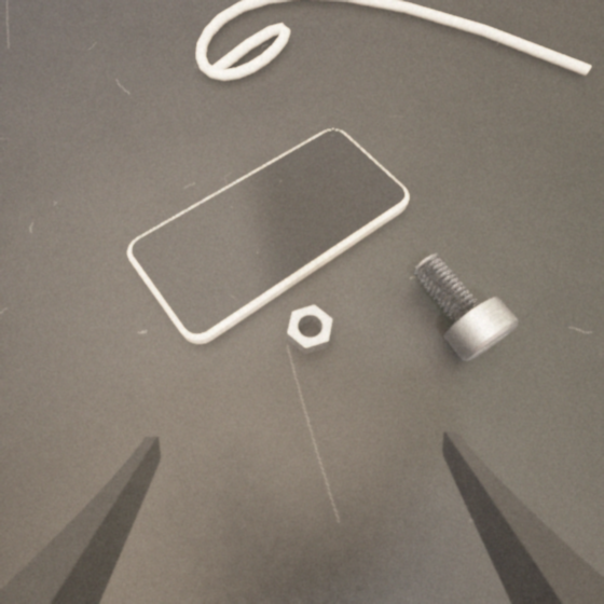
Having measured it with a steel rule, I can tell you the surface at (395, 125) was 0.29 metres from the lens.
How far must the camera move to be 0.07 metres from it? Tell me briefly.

That comes to 0.22 metres.

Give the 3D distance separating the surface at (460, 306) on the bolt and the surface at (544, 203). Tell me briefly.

I get 0.1 metres.

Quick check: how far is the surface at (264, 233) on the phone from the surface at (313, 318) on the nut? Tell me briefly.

Straight line: 0.05 metres.

